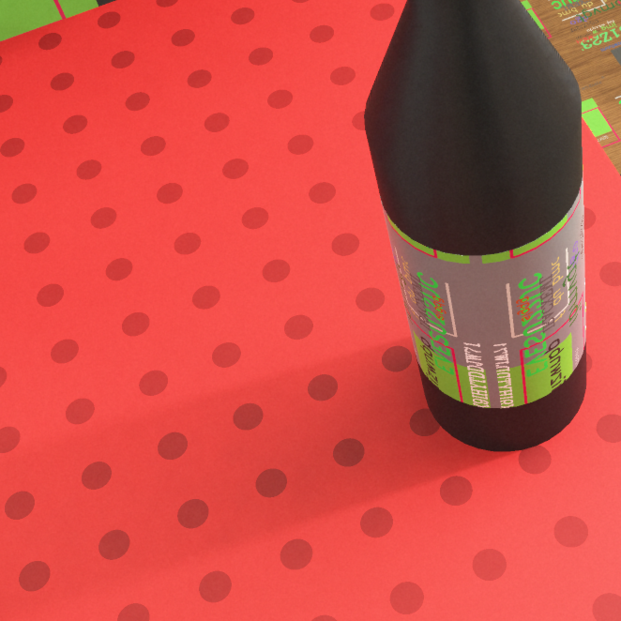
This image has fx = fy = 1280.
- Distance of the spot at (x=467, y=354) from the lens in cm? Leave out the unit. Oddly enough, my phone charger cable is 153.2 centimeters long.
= 51.1
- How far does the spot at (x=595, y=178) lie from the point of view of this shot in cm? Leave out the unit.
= 65.1
